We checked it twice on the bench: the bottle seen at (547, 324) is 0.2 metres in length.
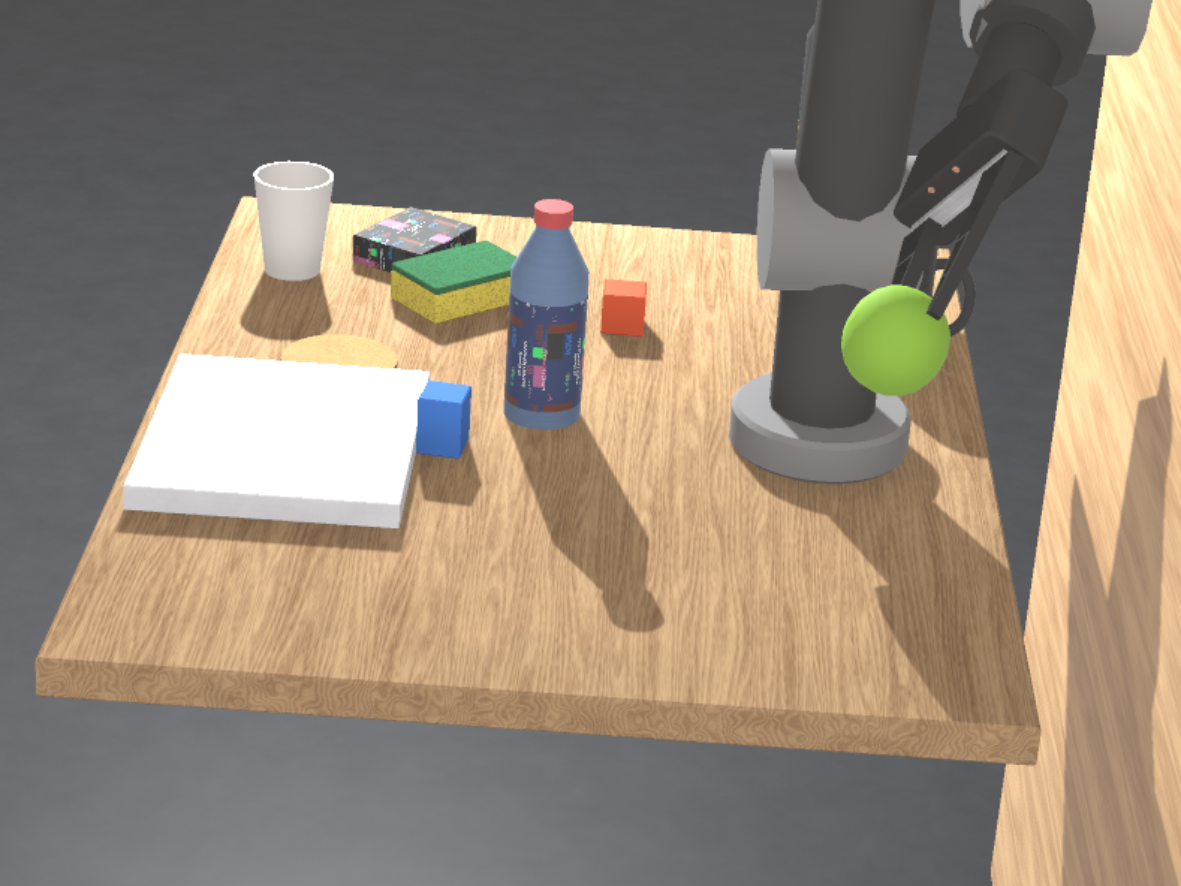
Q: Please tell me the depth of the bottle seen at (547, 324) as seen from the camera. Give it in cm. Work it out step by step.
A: Physical size = 20.0 cm (from the question)
Edges: (540, 429), (554, 200)
Size in the image = sqrt((554 - 540)^2 + (429 - 200)^2) = 229 px
Focal length: about 2780 px
Depth = focal length * physical size / size in the image = 2780 * 20.0 / 229 = 242.8 cm
